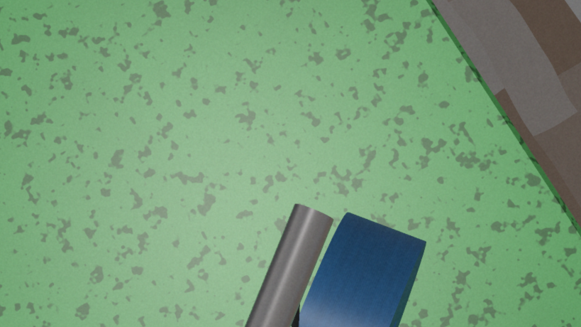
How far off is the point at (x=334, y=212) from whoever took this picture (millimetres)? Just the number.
765
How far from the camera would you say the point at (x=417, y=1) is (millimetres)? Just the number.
784
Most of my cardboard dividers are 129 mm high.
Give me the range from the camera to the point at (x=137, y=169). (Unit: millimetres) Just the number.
769
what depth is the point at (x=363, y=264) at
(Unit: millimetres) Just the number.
558
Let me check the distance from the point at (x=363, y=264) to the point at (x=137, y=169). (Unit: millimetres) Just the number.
220
